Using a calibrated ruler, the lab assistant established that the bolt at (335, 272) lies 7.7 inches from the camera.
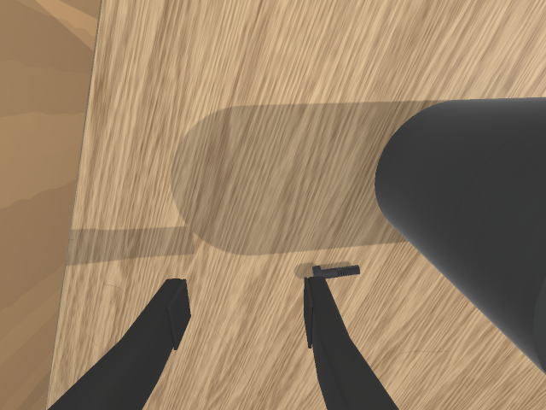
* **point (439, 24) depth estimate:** 6 inches
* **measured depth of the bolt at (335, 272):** 7.7 inches
